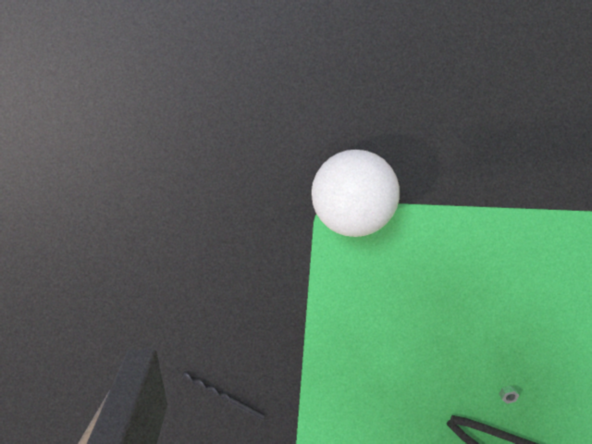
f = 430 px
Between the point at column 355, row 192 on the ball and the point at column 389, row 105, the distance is 0.052 m.
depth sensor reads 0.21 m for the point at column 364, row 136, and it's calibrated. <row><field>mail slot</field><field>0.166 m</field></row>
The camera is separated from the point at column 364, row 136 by 0.21 m.
